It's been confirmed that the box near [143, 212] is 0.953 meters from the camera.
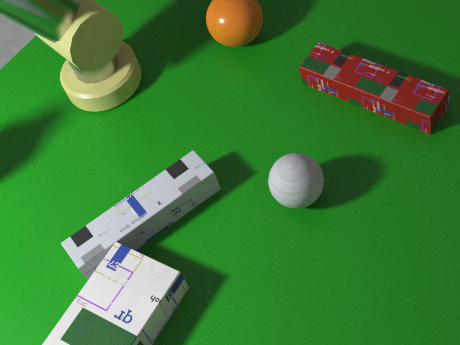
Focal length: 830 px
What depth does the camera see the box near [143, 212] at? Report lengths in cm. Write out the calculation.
Depth ≈ 95.3 cm (given)
So the depth is 95.3 cm.
